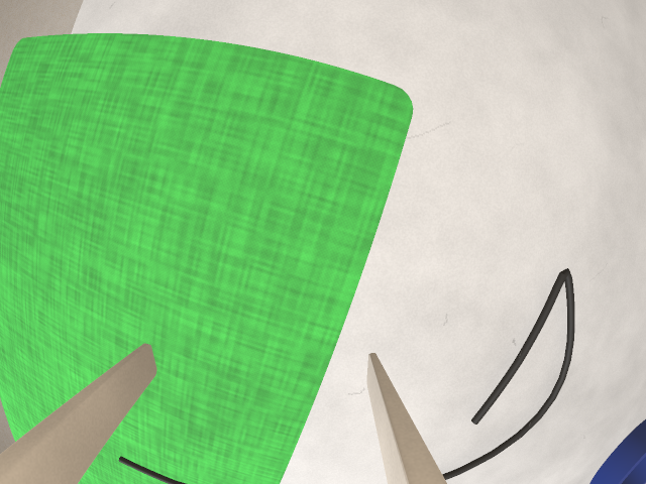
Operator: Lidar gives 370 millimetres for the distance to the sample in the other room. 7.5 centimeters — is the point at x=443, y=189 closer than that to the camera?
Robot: no
